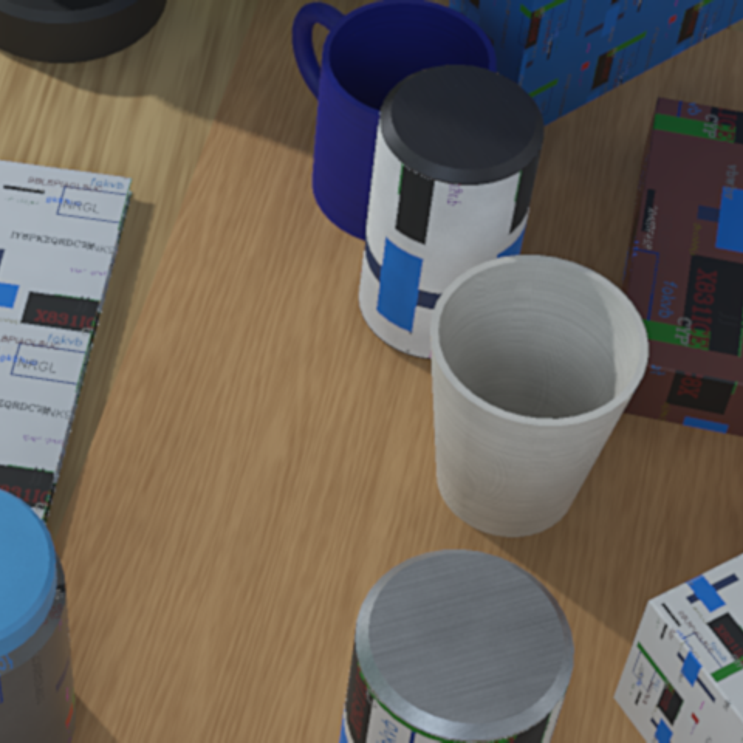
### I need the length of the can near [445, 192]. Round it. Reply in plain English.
My estimate is 0.13 metres.

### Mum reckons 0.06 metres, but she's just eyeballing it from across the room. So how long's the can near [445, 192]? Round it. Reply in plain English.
It's 0.13 metres long.

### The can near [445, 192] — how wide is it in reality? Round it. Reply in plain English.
0.06 metres wide.

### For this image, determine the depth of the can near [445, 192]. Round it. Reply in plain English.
Roughly 0.81 metres from the viewpoint.

